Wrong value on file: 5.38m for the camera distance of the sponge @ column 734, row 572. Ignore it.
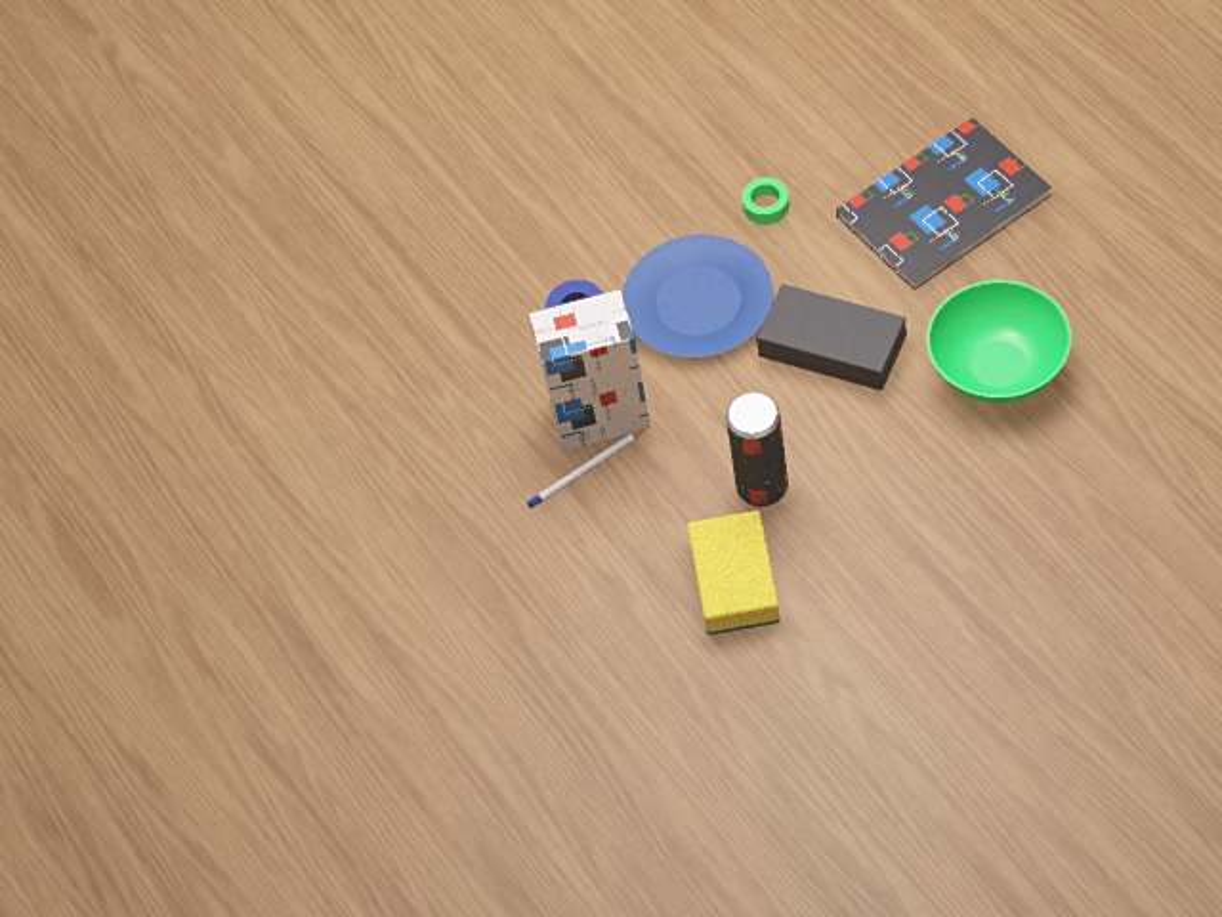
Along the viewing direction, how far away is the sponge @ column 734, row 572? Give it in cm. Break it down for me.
Real size ~ 7.3 cm
Opposite edges: (697, 579), (770, 566)
Apparent size = sqrt((770 - 697)**2 + (579 - 566)**2) = 74 px
Focal length ~ 2860 px
Depth = focal length * real size / apparent size = 2860 * 7.3 / 74 = 282.1 cm
